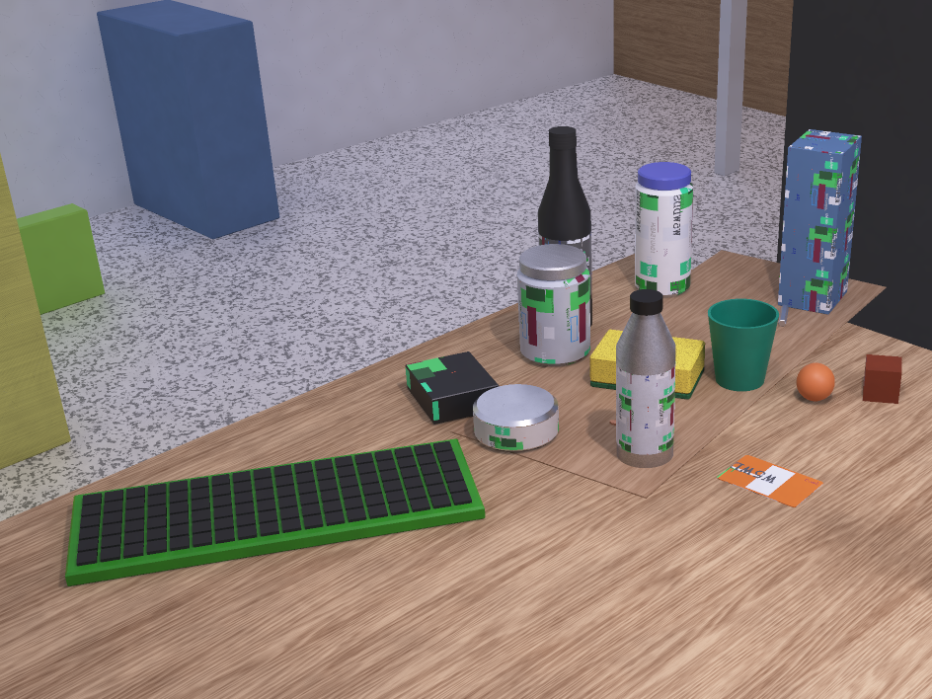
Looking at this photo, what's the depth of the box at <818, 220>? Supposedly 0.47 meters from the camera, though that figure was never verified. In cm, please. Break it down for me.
True size ≈ 8.3 cm
Opposite edges: (784, 218), (852, 225)
Size in pixels = √((852 - 784)² + (225 - 218)²) = 68 px
Focal length ≈ 1310 px
Depth = focal length × true size / size in pixels = 1310 × 8.3 / 68 = 159.9 cm
